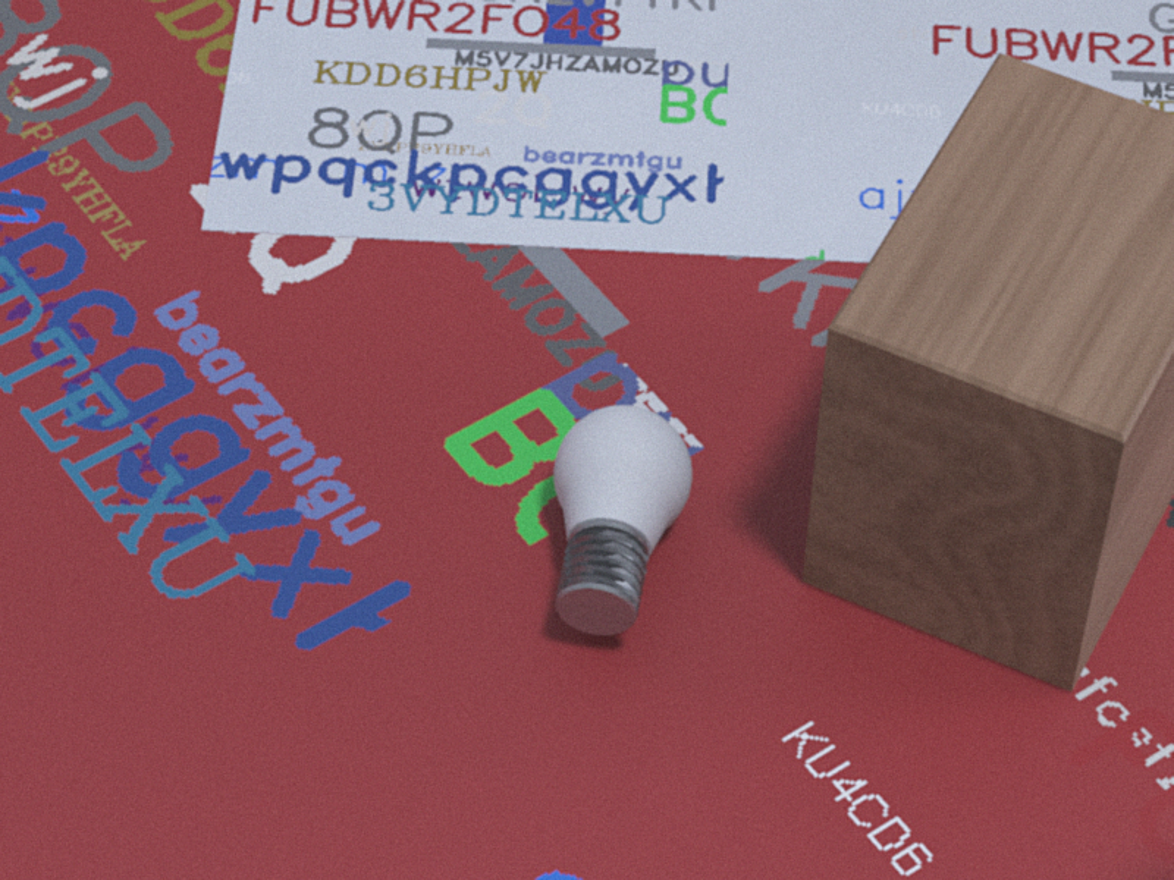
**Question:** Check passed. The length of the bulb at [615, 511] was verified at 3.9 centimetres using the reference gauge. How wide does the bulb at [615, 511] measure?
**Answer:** 1.9 centimetres

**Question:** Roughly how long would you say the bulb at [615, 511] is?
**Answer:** 3.9 centimetres end to end.

